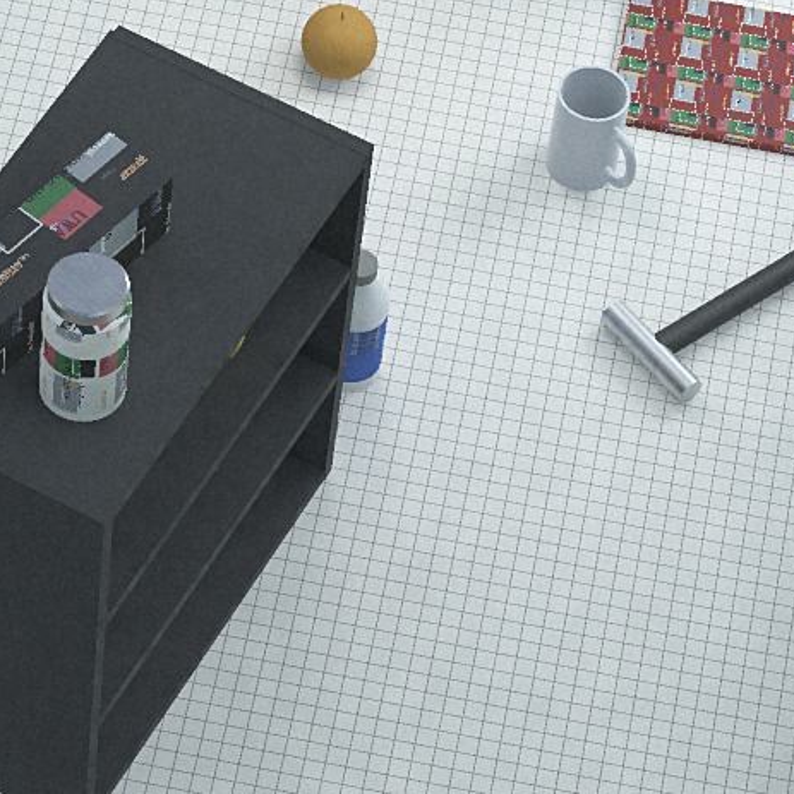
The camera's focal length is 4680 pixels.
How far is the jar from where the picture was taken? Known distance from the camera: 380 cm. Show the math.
Distance ~ 380.0 cm (from the question)
No estimate is needed, so the answer is 380.0 cm.
